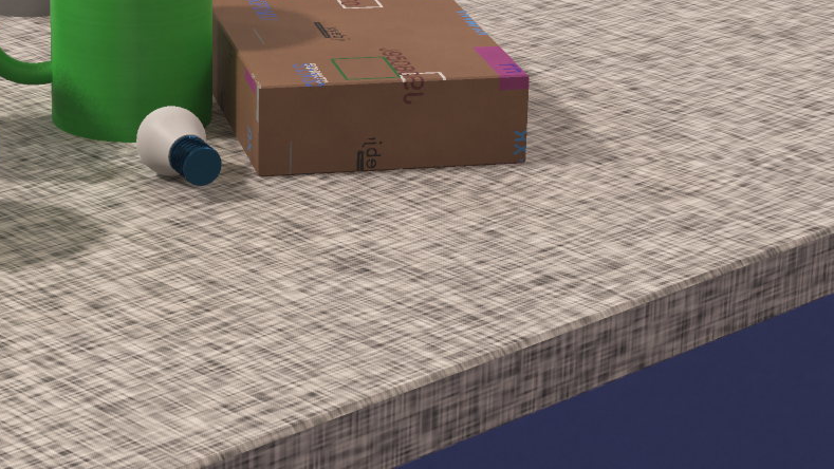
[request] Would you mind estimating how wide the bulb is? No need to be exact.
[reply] 3 cm
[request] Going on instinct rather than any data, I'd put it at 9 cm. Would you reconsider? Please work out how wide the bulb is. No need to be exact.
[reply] 3 cm
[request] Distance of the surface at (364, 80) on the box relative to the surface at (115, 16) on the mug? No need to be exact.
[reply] 11 cm
